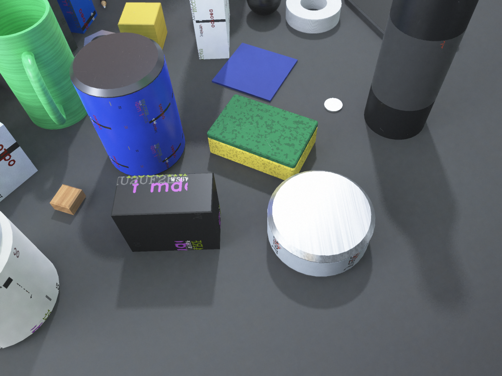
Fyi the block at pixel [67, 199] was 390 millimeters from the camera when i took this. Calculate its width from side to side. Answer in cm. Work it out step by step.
Distance: about 39.0 cm (as stated)
Endpoints: (57, 192), (79, 206)
Size in the image = sqrt((79 - 57)^2 + (206 - 192)^2) = 26 px
Focal length: about 440 px
Actual size = distance * size in the image / focal length = 39.0 * 26 / 440 = 2.3 cm
